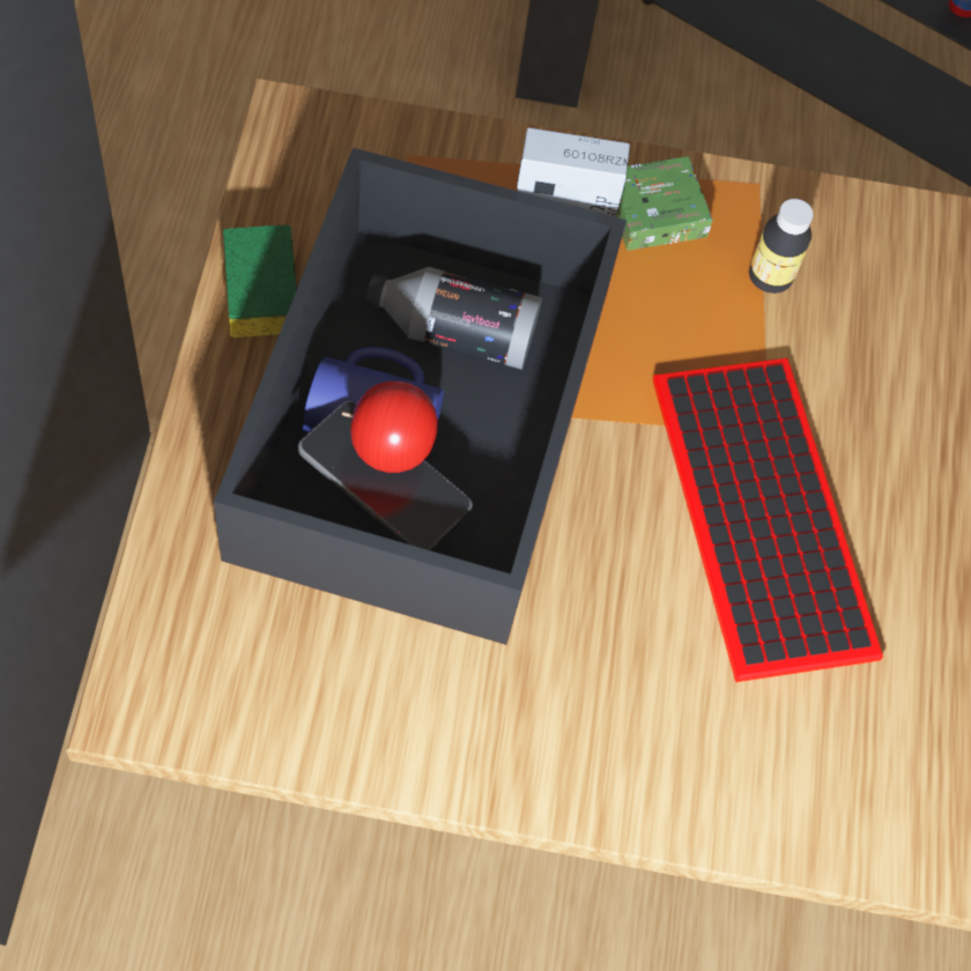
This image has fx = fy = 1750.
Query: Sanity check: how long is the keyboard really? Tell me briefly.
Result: About 30 centimeters, I think.
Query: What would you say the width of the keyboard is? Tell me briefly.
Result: roughly 13 centimeters
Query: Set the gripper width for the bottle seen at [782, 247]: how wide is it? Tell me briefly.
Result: That'd be about 4 centimeters.
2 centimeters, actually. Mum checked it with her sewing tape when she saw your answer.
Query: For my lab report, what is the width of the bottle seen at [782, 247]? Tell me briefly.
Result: No need to estimate: it's 2 centimeters.
